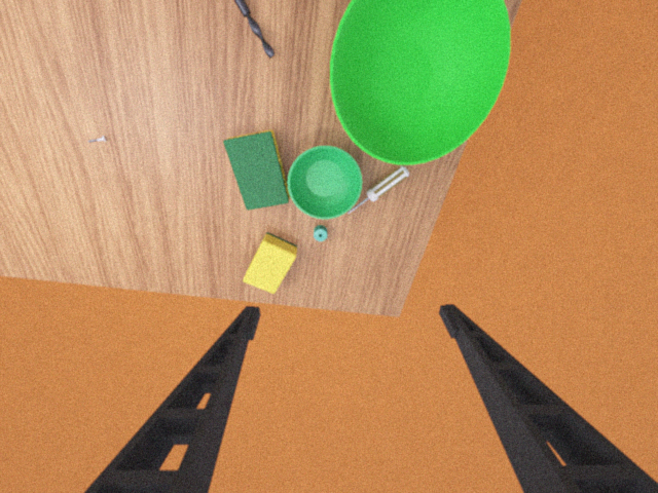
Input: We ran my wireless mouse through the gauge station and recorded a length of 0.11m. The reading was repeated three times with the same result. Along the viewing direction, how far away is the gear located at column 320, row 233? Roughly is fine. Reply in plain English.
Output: Roughly 0.43m from the viewpoint.
